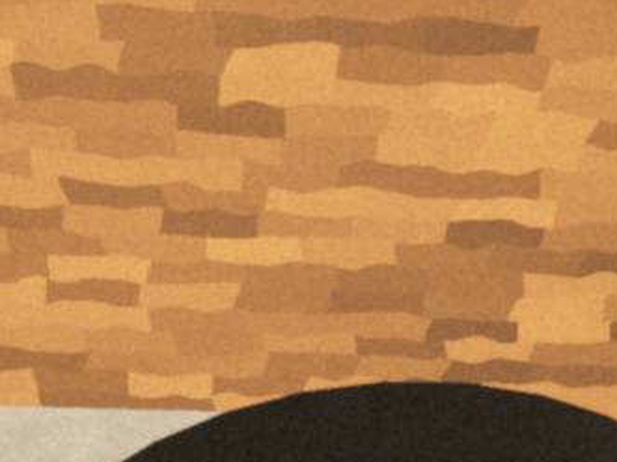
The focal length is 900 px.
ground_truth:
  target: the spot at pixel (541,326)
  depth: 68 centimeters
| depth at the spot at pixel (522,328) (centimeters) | 68 |
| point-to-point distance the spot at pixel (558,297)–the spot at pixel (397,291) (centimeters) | 12 |
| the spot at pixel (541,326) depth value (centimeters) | 68 |
